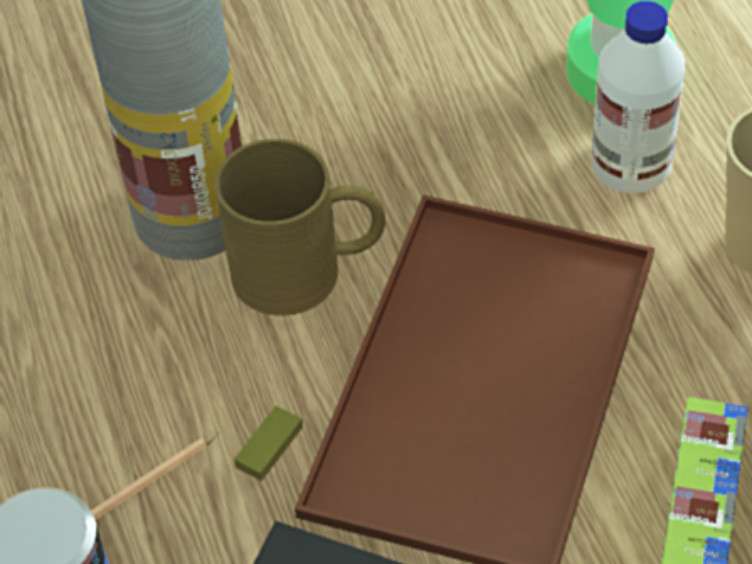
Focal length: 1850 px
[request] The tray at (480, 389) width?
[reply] Maybe 0.18 m.
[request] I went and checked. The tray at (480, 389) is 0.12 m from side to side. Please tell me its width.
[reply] 0.12 m
